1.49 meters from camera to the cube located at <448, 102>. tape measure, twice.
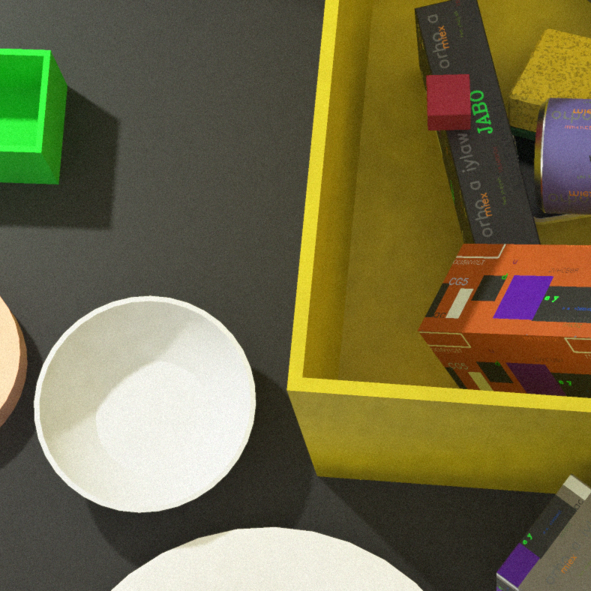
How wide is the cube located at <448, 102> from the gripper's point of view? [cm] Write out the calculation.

Distance from the camera = 149.0 cm (given)
Opposite edges: (426, 103), (469, 101)
Size in pixels = √((469 − 426)² + (103 − 101)²) = 43 px
Focal length ≈ 2460 px
Actual size = distance from the camera × size in pixels / focal length = 149.0 × 43 / 2460 = 2.6 cm
